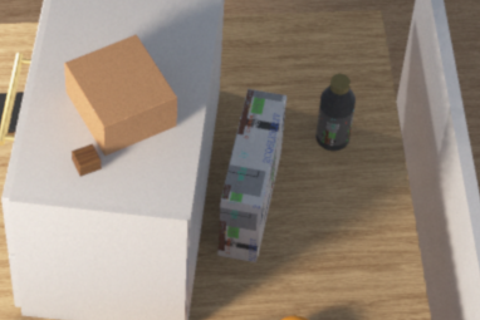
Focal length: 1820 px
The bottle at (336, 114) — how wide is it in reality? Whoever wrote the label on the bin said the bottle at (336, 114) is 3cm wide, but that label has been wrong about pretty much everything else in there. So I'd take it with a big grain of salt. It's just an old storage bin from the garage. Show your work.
Distance ~ 278.2 cm
Edge pixels: (320, 110), (352, 114)
Size in pixels = sqrt((352 - 320)**2 + (114 - 110)**2) = 32 px
Real size = distance * size in pixels / focal length = 278.2 * 32 / 1820 = 4.9 cm
